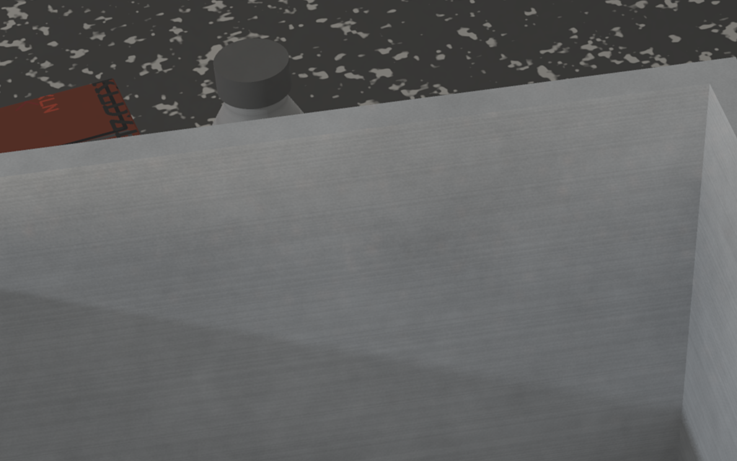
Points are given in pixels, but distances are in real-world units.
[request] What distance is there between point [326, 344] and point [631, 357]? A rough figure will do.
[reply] 13cm
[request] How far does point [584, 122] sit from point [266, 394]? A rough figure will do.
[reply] 17cm
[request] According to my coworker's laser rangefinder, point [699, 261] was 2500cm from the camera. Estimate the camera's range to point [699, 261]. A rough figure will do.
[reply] 2500cm can't be right. It looks like about 67cm.
